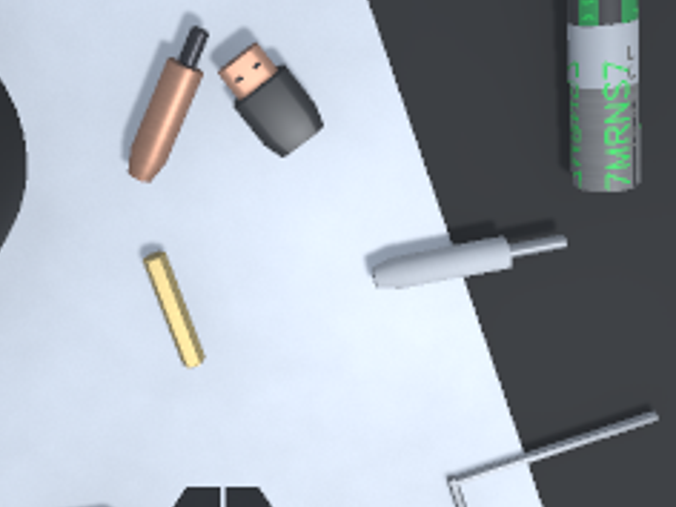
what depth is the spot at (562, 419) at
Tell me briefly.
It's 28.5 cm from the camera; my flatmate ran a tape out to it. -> It's 28.5 cm away.
